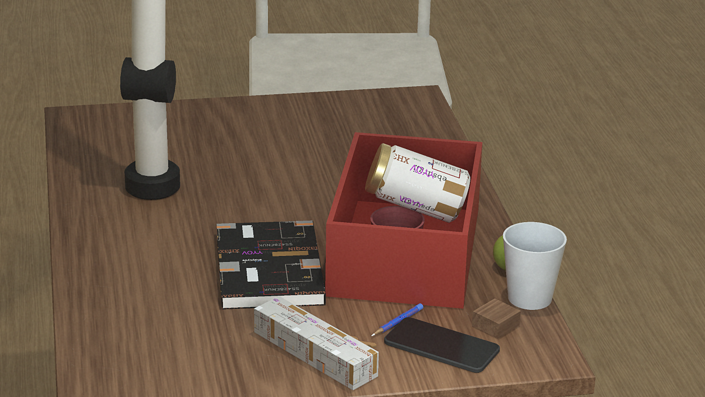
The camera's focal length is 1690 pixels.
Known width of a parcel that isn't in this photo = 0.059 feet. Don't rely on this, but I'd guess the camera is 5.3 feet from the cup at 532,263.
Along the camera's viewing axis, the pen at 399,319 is 7.8 feet out.
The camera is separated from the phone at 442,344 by 7.6 feet.
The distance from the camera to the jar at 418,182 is 8.1 feet.
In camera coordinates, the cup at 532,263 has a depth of 7.8 feet.
